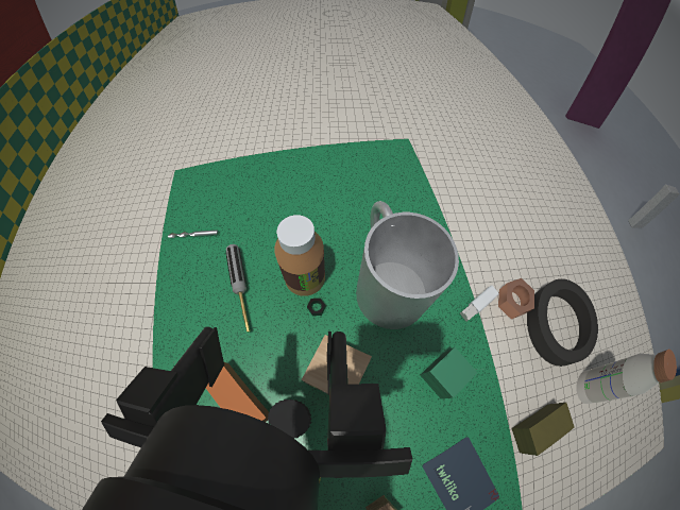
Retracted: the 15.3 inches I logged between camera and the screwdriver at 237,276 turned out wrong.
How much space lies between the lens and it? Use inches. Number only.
11.7
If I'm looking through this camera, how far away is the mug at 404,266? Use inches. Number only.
12.6
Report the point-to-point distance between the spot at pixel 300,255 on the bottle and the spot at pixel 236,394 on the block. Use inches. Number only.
5.3
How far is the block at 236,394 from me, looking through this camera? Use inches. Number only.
9
